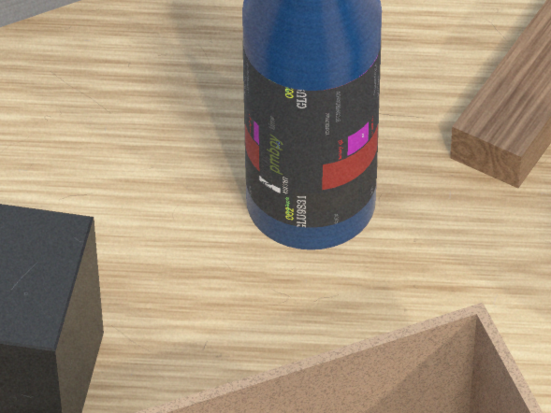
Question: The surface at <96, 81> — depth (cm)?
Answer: 131.4

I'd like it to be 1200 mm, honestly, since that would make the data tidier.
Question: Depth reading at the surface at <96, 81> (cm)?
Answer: 131.4

